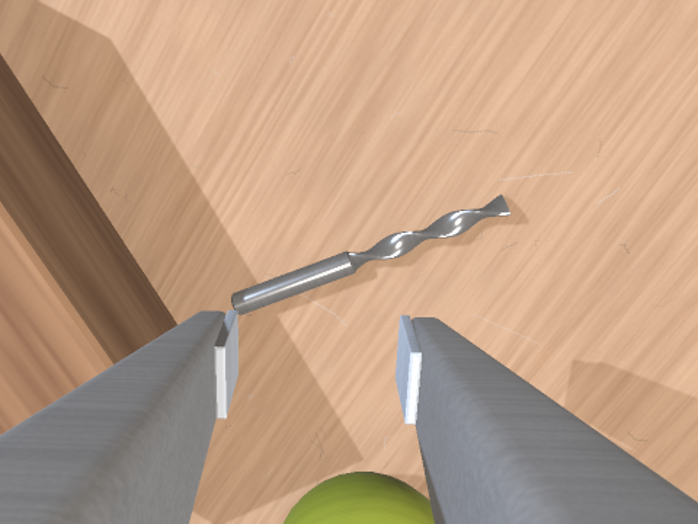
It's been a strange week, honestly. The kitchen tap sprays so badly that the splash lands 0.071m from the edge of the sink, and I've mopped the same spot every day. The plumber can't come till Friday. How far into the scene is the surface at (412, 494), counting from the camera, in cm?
approx. 18.4cm
